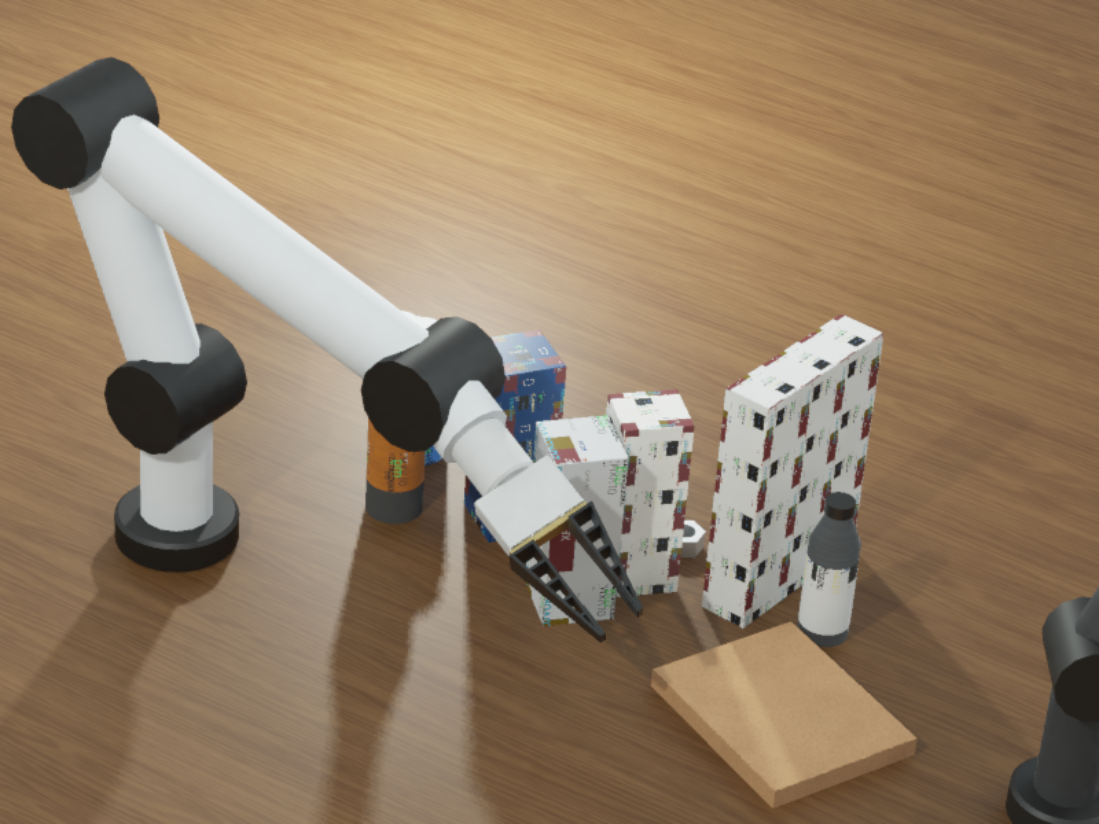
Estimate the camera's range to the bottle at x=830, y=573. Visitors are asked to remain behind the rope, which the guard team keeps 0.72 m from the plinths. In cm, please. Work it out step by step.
Actual size ≈ 5.1 cm
Edges: (805, 565), (856, 573)
Size in pixels = √((856 − 805)² + (573 − 565)²) = 52 px
Focal length ≈ 3060 px
Distance = focal length × actual size / size in pixels = 3060 × 5.1 / 52 = 300.1 cm
